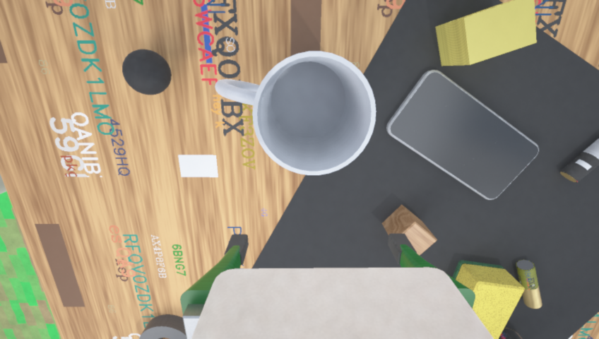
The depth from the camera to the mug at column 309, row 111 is 28.6 cm.
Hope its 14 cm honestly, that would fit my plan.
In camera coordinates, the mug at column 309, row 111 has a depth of 28.6 cm.
